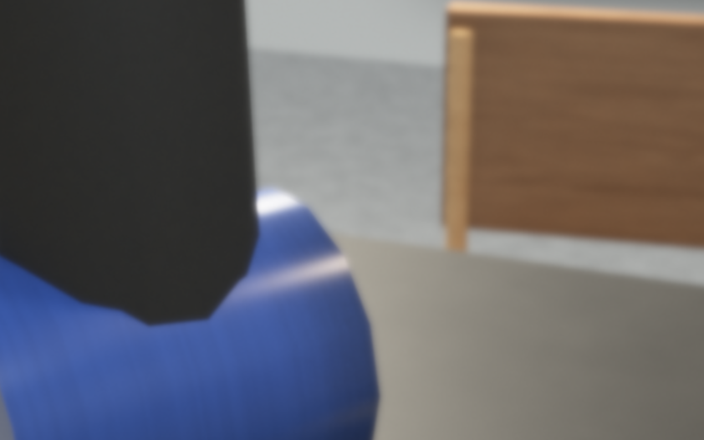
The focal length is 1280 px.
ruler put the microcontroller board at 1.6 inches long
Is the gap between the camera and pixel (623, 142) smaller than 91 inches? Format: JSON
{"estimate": true}

